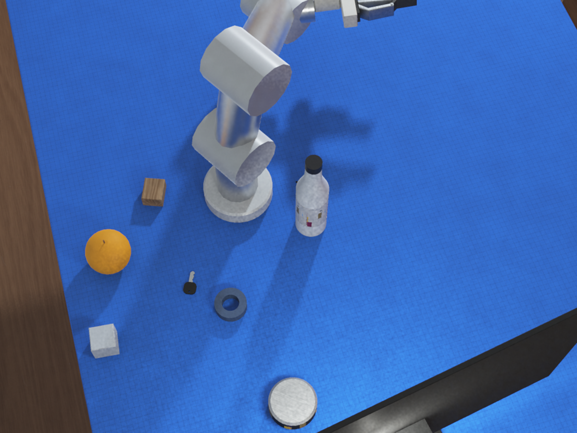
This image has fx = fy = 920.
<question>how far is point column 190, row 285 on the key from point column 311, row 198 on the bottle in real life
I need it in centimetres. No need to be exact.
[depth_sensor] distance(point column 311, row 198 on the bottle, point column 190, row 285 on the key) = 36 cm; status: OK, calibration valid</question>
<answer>36 cm</answer>
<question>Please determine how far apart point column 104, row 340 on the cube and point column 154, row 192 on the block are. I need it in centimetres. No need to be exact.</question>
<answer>39 cm</answer>
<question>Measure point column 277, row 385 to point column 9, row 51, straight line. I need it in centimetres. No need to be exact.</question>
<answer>210 cm</answer>
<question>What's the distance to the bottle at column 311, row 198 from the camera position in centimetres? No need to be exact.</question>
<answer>204 cm</answer>
